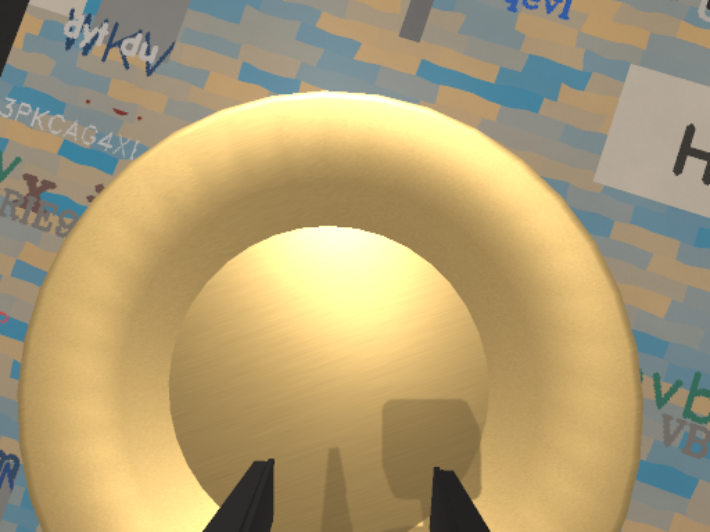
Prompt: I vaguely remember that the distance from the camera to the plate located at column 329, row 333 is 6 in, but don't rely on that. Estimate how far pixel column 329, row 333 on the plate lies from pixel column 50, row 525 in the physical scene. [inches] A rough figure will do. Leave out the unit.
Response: 5

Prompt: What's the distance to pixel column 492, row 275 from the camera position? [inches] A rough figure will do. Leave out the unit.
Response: 7

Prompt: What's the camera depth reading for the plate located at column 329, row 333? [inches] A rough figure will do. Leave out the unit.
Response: 7

